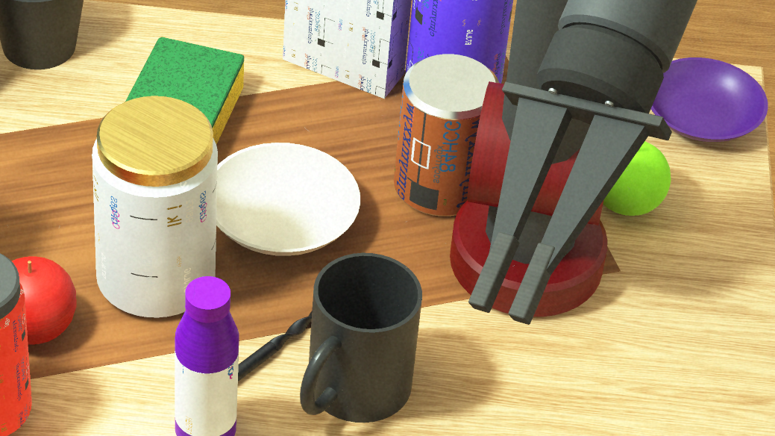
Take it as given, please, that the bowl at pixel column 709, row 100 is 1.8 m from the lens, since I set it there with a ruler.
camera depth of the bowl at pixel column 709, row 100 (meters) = 1.8
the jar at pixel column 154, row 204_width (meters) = 0.1
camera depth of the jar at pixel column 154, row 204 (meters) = 1.5
